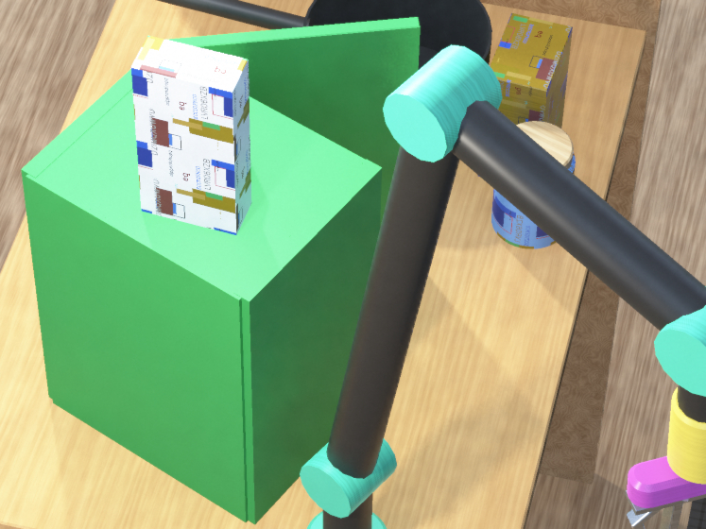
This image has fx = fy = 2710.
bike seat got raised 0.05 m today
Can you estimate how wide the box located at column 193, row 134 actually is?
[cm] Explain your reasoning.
Distance ~ 233.7 cm
Opposite edges: (136, 136), (250, 134)
Size in the image = sqrt((250 - 136)**2 + (136 - 134)**2) = 114 px
True size = distance * size in the image / focal length = 233.7 * 114 / 2710 = 9.8 cm
